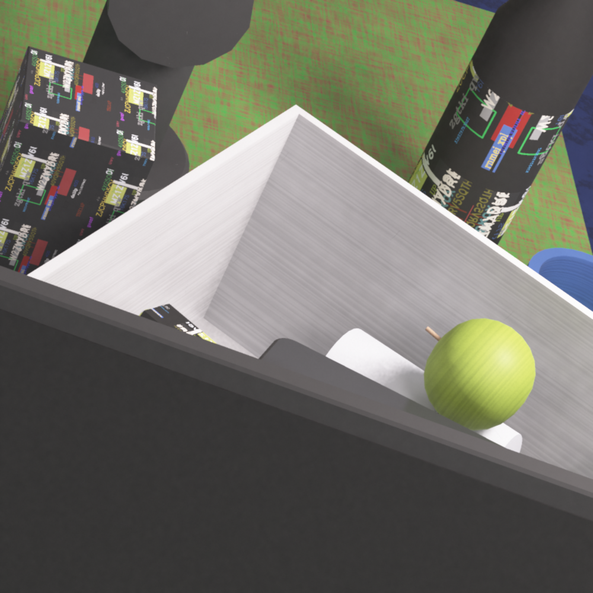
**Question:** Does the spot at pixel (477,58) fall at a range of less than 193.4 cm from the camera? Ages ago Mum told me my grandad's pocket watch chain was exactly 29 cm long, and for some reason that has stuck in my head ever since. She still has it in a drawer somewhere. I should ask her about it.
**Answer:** Yes

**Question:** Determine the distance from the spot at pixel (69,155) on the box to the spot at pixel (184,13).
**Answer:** Straight line: 21 cm.

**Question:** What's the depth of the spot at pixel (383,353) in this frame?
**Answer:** Roughly 128.8 cm from the viewpoint.

